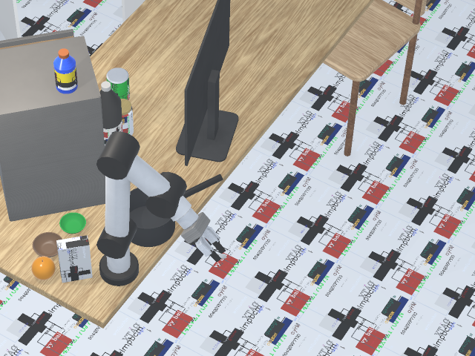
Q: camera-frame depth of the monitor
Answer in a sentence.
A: The camera is separated from the monitor by 4.43 m.
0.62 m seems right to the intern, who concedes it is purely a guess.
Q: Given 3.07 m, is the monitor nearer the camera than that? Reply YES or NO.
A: NO
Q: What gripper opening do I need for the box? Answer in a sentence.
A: The span of the box from edge to edge is 0.09 m.
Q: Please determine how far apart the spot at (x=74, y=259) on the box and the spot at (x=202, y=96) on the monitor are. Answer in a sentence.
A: In the real scene, the spot at (x=74, y=259) on the box and the spot at (x=202, y=96) on the monitor are separated by 0.66 m, point to point.
